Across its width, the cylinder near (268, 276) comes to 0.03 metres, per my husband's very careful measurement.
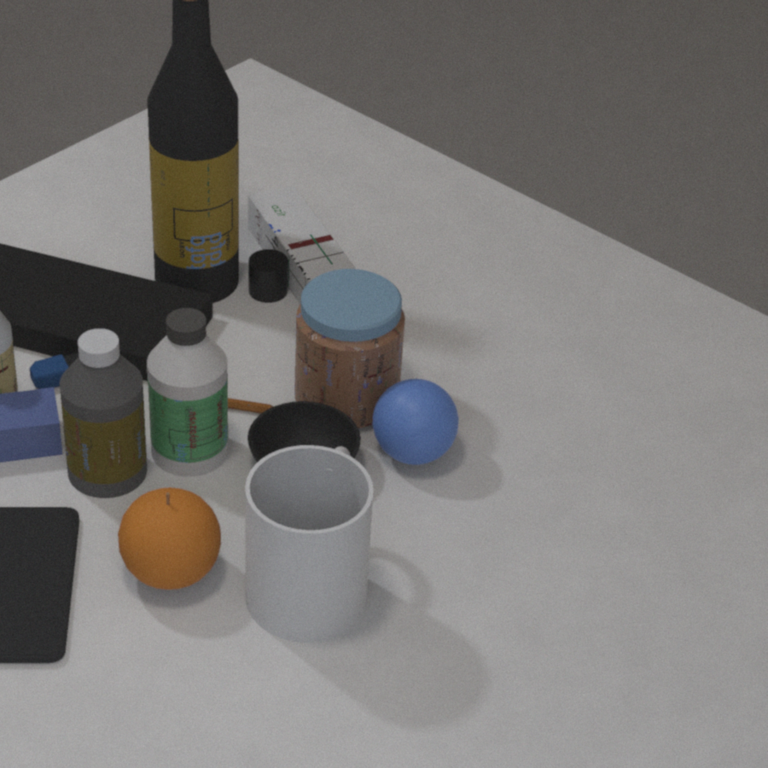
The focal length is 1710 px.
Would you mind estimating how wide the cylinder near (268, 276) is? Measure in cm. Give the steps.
Physical size ~ 3.0 cm (as stated)
No estimate is needed, so the answer is 3.0 cm.
